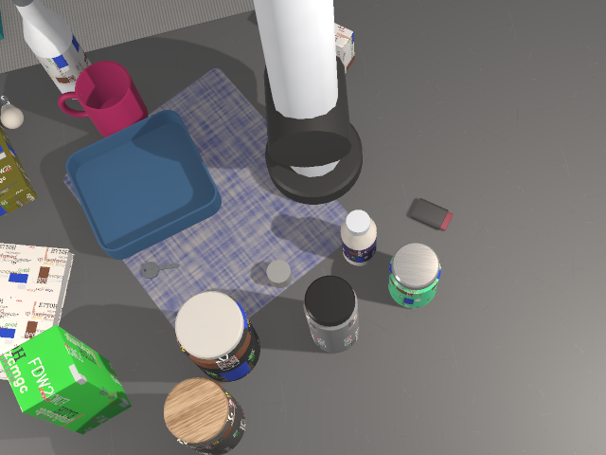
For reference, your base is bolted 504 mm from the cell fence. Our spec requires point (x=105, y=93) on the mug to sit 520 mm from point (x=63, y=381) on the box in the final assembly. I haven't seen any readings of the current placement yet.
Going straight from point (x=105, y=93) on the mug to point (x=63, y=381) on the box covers 491 mm.
